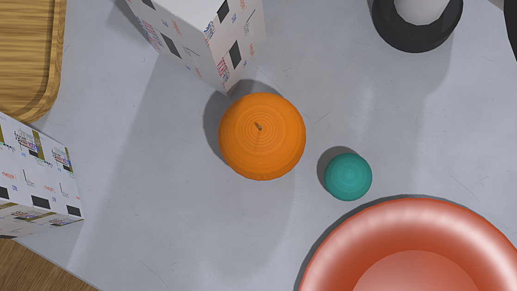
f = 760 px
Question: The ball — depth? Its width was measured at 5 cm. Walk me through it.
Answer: Actual span = 5.0 cm (your figure)
Edge pixels: (323, 176), (372, 176)
Apparent span = 372 - 323 = 49 px
Depth = focal length * actual span / apparent span = 760 * 5.0 / 49 = 77.6 cm
